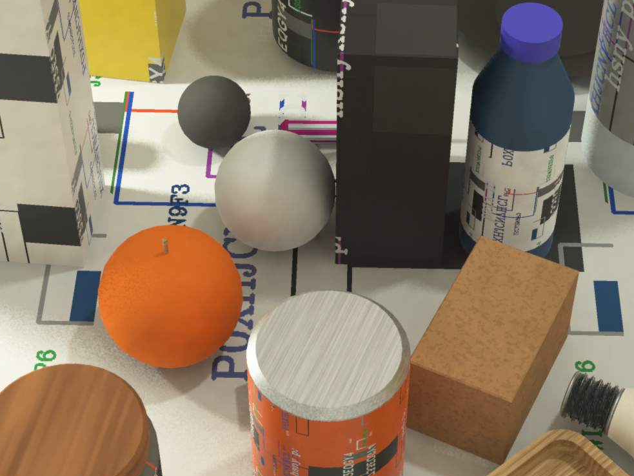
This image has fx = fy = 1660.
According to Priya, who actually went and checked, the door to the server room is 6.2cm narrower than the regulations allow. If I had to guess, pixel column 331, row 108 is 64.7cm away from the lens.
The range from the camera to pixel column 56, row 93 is 82.2cm.
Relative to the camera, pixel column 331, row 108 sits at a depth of 100.4cm.
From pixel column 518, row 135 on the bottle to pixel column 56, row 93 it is 23.2cm.
